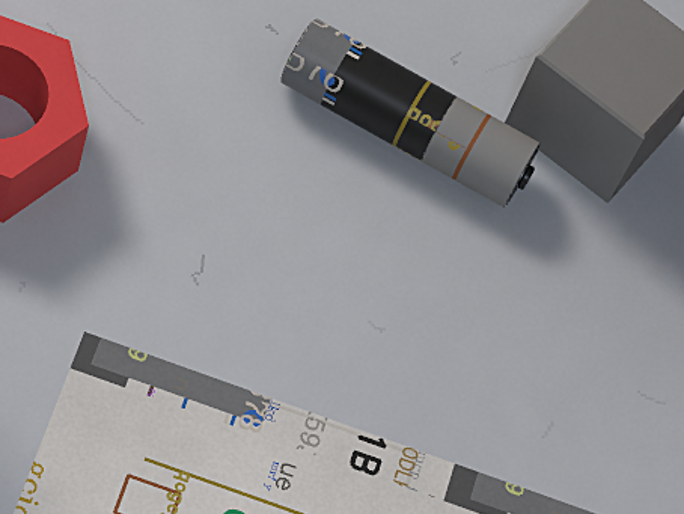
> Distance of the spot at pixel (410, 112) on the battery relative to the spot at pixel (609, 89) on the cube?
38 mm
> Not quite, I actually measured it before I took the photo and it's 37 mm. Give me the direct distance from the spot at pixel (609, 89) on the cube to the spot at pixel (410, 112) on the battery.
37 mm
